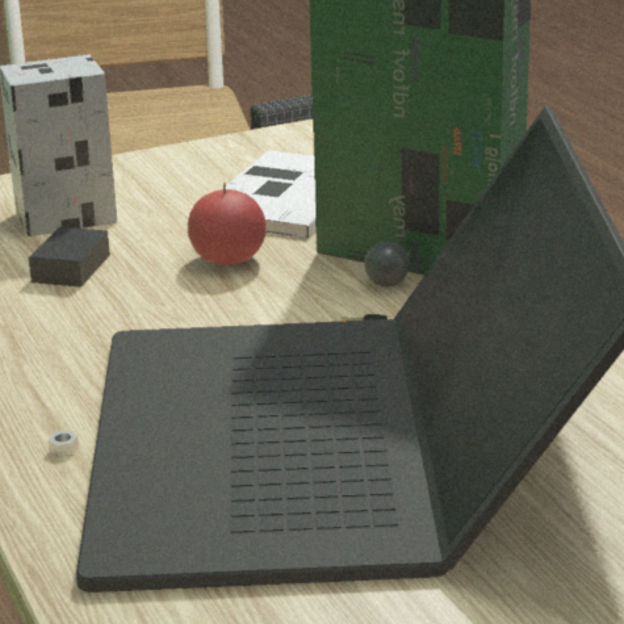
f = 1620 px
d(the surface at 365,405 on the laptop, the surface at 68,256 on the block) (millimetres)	364
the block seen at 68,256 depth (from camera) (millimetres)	1450
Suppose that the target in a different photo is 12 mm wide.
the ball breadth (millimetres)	39
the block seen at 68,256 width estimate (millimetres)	70
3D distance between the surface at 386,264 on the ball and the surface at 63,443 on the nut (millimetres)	360
